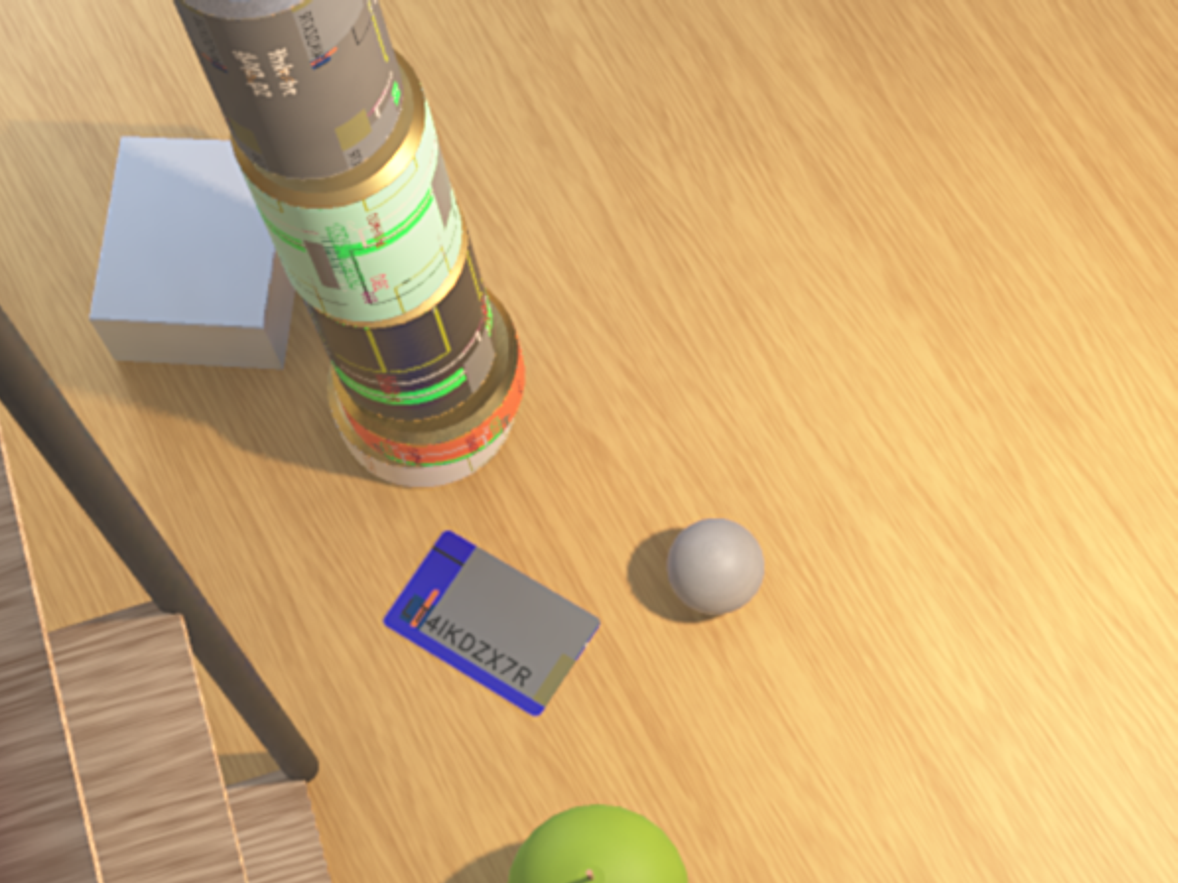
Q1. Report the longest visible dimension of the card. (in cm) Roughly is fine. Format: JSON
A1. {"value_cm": 9}

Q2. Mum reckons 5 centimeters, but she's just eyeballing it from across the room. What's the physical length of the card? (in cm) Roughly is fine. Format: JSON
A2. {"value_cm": 9}

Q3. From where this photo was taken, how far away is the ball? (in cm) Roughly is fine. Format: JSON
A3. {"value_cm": 114}

